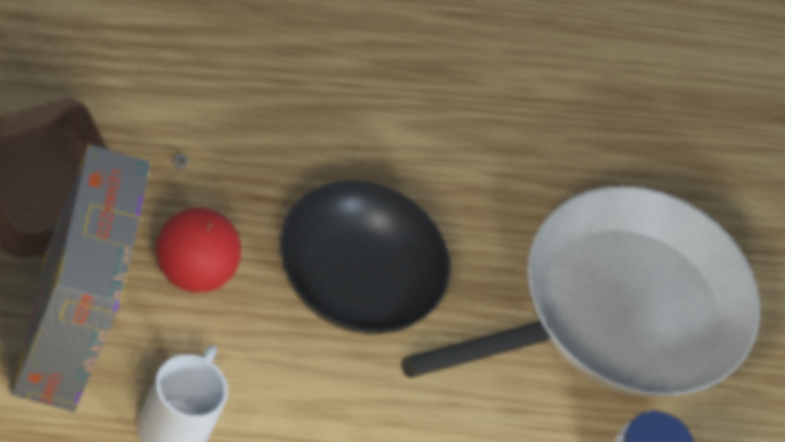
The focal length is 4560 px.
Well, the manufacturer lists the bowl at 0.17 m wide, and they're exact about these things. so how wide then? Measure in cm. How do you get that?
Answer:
Physical span ≈ 17.0 cm, as given
So the width is 17.0 cm.
